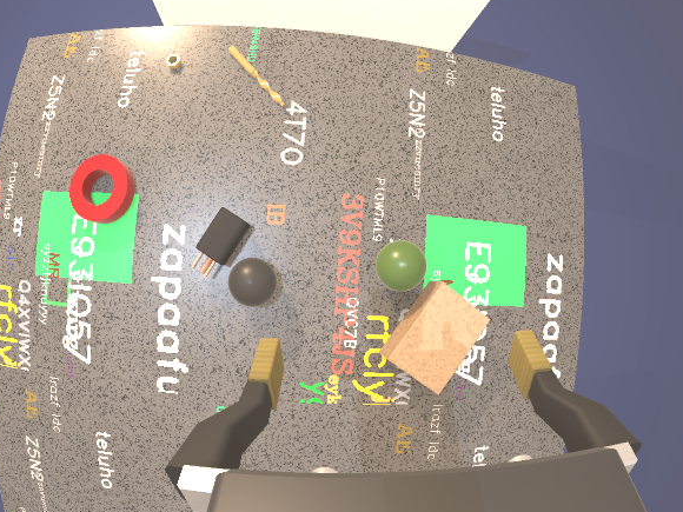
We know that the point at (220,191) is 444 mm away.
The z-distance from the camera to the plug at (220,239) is 407 mm.
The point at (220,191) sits 444 mm from the camera.
